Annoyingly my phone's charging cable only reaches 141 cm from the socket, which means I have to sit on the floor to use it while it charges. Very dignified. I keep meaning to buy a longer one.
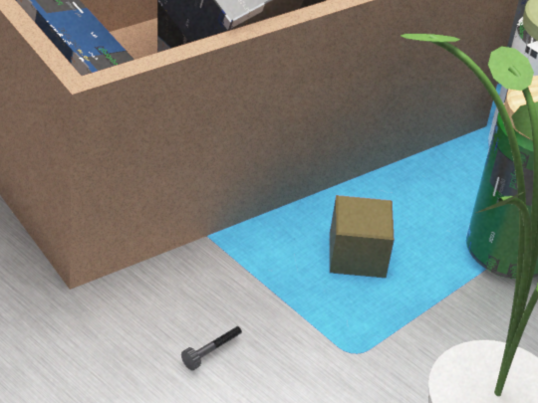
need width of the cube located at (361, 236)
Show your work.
Distance from the camera ≈ 96.0 cm
Edges: (329, 233), (393, 239)
Apparent size = √((393 - 329)² + (239 - 233)²) = 64 px
Focal length ≈ 1390 px
Real size = distance from the camera · apparent size / focal length = 96.0 · 64 / 1390 = 4.4 cm
